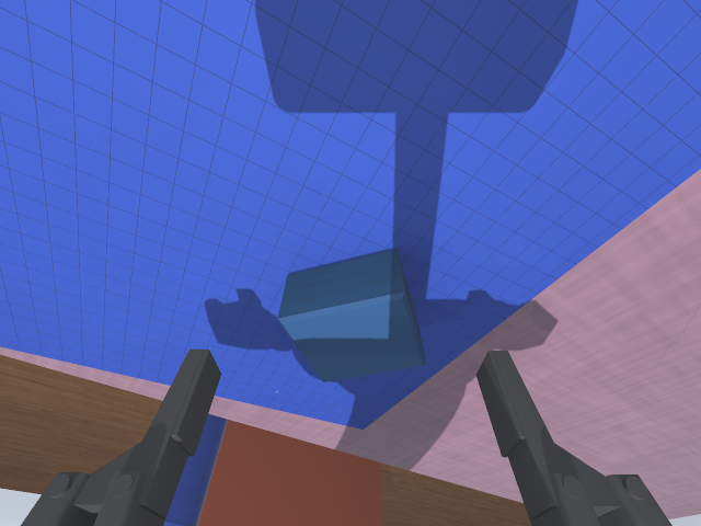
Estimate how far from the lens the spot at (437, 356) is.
Seen from the camera, the spot at (437, 356) lies at a depth of 17.6 cm.

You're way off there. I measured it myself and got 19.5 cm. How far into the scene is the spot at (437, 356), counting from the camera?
The distance between the lens and the spot at (437, 356) is 19.5 cm.

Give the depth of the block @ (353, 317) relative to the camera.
Seen from the camera, the block @ (353, 317) lies at a depth of 12.6 cm.

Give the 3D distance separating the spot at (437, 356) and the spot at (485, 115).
From the spot at (437, 356) to the spot at (485, 115) it is 13.9 cm.

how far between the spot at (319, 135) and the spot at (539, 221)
Taking depth into account, the spot at (319, 135) and the spot at (539, 221) are 9.5 cm apart.

